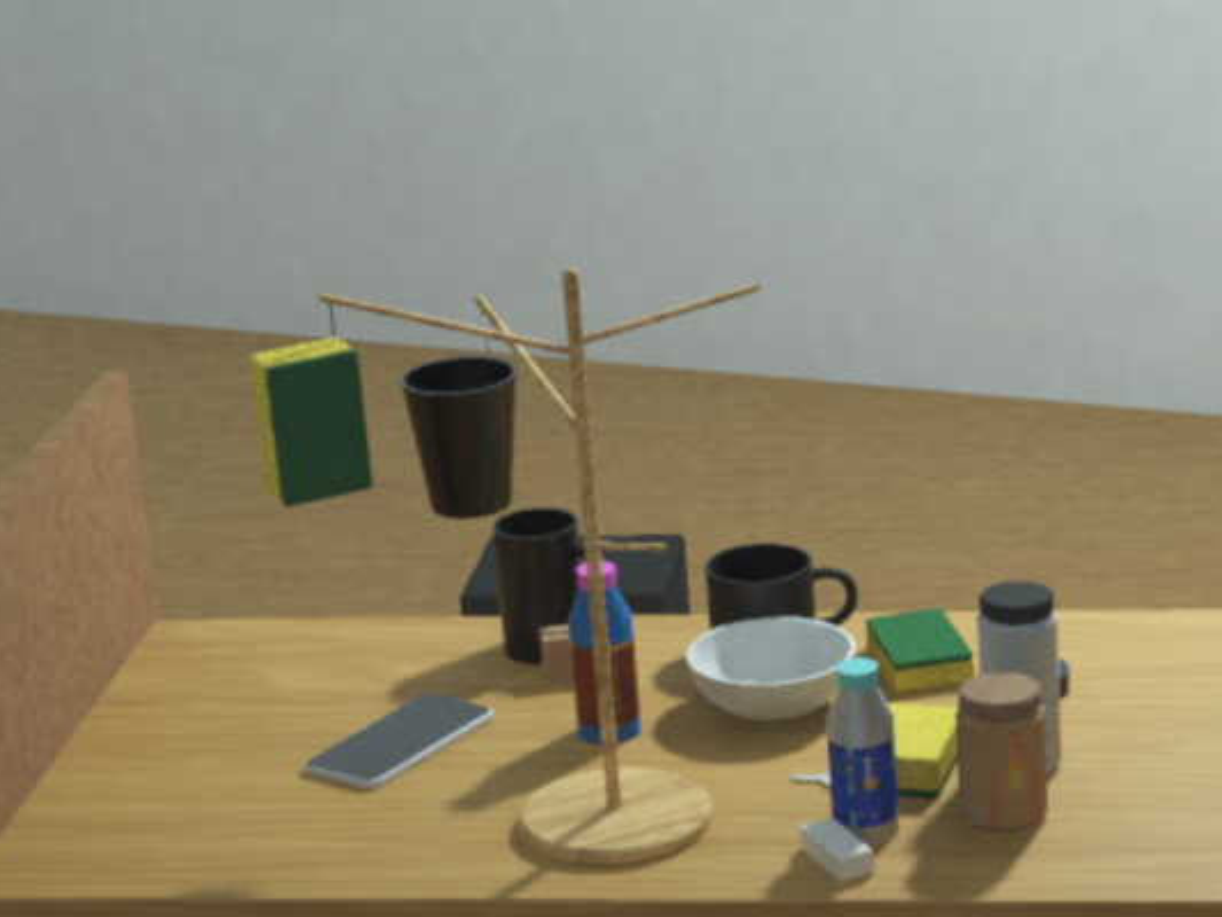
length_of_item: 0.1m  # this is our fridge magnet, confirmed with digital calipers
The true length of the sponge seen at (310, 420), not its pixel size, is 0.1m.
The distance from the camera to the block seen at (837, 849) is 2.4m.
